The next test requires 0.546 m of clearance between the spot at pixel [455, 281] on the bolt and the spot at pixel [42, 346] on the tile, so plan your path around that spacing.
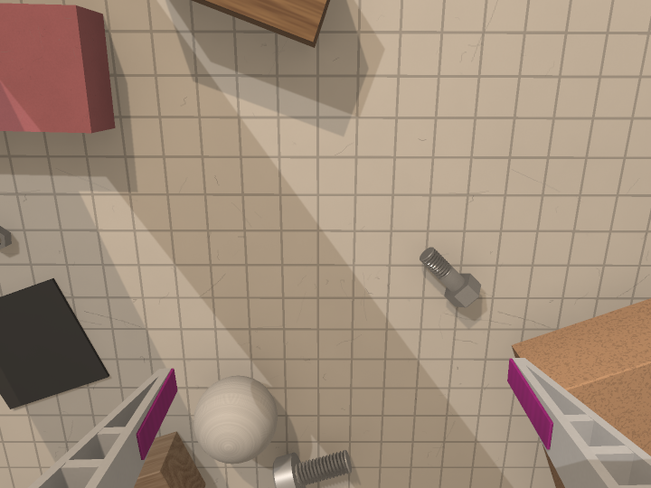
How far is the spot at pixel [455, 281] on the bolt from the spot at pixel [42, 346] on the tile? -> around 0.275 m
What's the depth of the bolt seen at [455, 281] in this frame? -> around 0.299 m
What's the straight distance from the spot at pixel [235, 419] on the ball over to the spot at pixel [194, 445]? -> around 0.088 m
